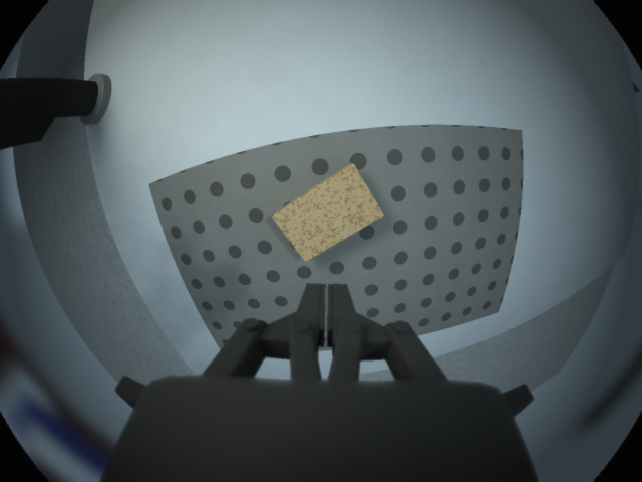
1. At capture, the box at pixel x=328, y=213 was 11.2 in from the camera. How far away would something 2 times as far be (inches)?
22.4 in.
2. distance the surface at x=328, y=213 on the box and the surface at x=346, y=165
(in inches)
2.8 in.
